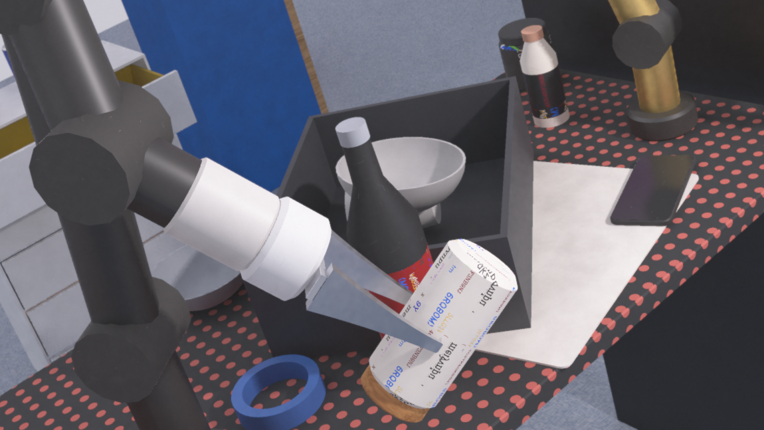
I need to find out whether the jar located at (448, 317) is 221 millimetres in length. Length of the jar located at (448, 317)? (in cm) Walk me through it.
Depth: about 91.6 cm
Opposite edges: (384, 410), (490, 253)
Size in pixels = sqrt((490 - 384)^2 + (410 - 253)^2) = 189 px
Focal length: about 1080 px
Actual size = depth * size in pixels / focal length = 91.6 * 189 / 1080 = 16.0 cm
